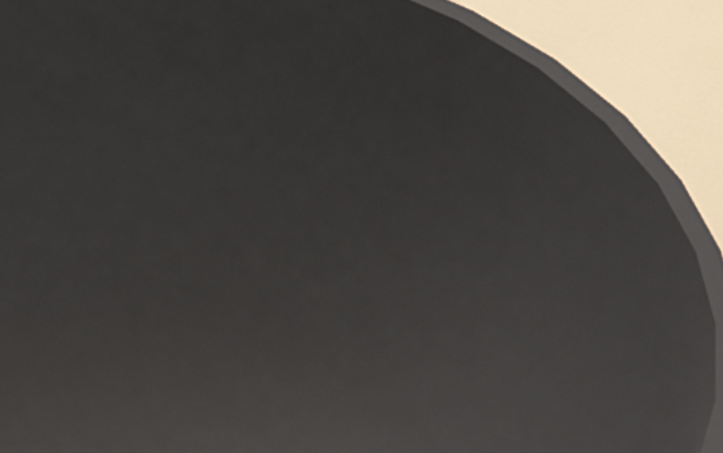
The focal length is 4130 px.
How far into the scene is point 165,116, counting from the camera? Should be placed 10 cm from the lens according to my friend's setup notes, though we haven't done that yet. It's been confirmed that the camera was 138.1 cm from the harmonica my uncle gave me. 53.5 cm
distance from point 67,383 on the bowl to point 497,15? 11.1 cm
